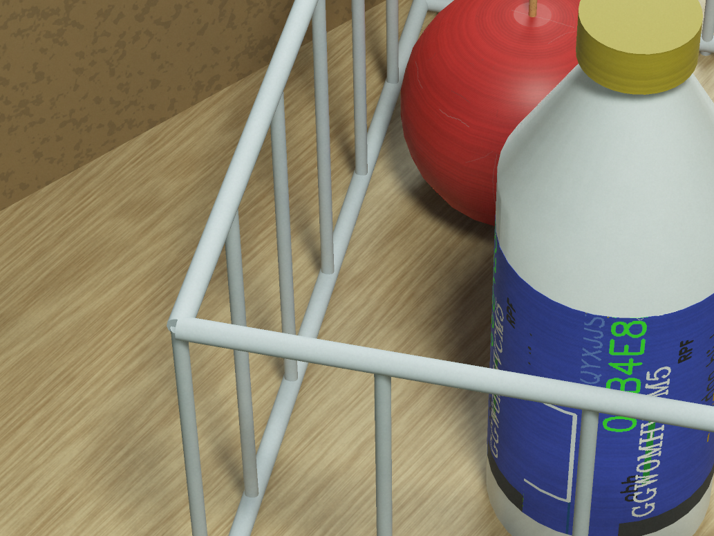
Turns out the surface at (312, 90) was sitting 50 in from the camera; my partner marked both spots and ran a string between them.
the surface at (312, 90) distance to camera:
50 in.
